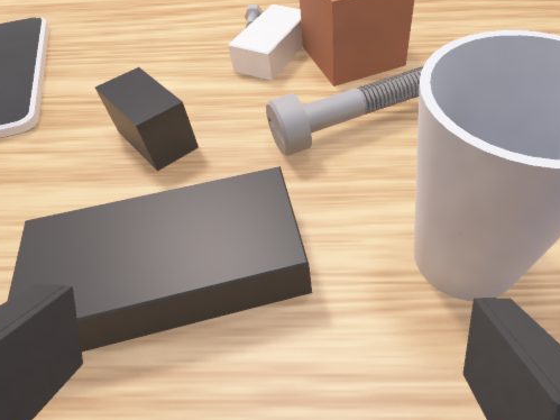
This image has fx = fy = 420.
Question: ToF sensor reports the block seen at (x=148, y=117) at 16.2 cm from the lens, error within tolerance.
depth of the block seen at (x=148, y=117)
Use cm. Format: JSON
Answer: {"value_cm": 16.2}

